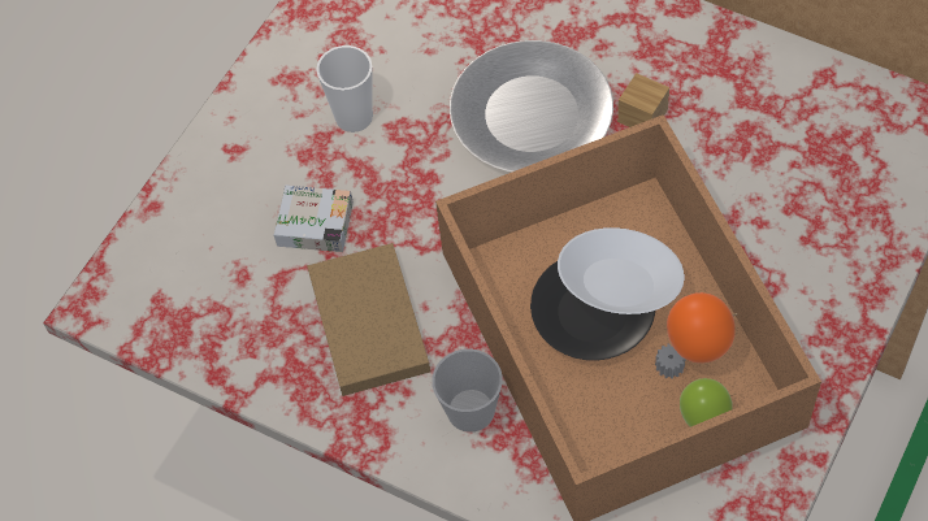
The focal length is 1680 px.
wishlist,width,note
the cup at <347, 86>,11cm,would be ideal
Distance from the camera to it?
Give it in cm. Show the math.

Real size ≈ 6.0 cm
Edge pixels: (323, 90), (371, 87)
Apparent size = sqrt((371 - 323)^2 + (90 - 87)^2) = 48 px
Depth = focal length * real size / apparent size = 1680 * 6.0 / 48 = 210.0 cm
